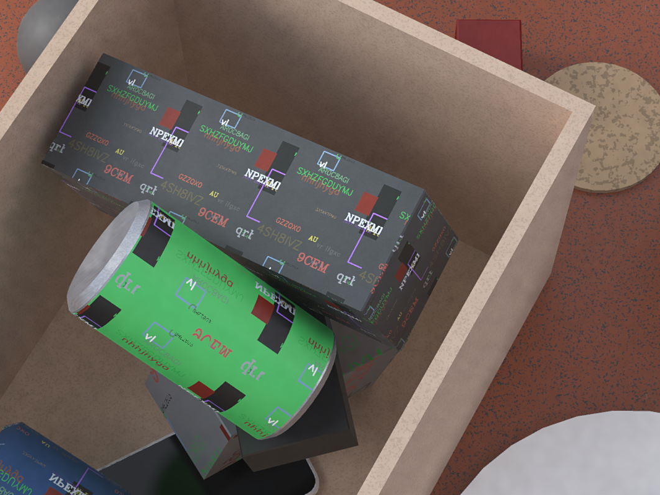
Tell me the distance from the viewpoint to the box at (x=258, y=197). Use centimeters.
About 87.7 cm.

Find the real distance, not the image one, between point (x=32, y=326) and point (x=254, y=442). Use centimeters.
Looks like 20.4 cm.

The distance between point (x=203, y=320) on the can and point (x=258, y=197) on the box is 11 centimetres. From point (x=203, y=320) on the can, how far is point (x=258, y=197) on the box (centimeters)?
It comes to 11 cm.

